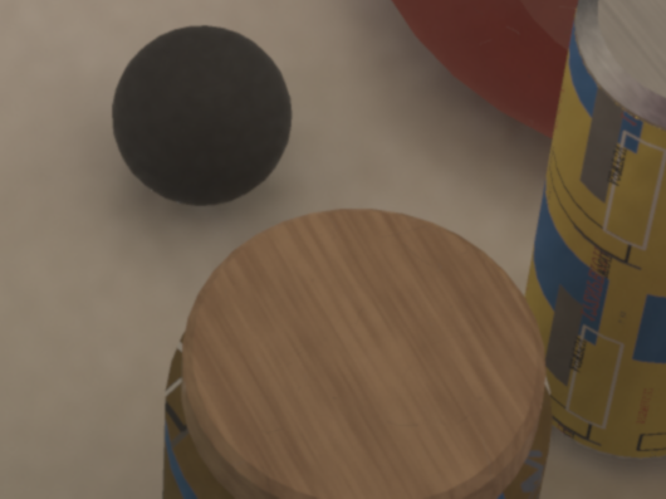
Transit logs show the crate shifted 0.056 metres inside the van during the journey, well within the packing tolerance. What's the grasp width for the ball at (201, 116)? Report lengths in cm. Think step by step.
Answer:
Distance from the camera ≈ 80.2 cm
Opposite edges: (138, 179), (265, 52)
Size in pixels = sqrt((265 - 138)^2 + (179 - 52)^2) = 180 px
Focal length ≈ 3420 px
True size = distance from the camera * size in pixels / focal length = 80.2 * 180 / 3420 = 4.2 cm
